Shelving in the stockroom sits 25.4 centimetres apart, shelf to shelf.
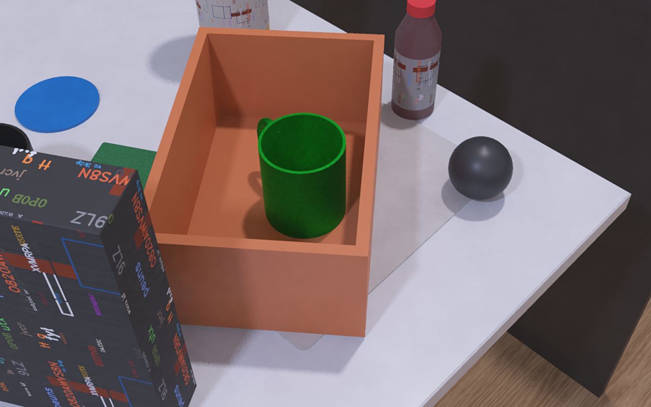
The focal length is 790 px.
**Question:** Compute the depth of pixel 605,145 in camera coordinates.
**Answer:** ~119.6 centimetres

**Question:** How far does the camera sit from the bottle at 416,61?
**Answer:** ~86.7 centimetres

